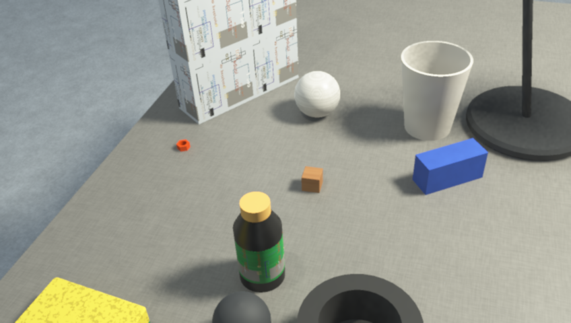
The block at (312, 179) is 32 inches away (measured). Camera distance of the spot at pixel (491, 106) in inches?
~37 inches.
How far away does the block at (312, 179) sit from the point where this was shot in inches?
32 inches.
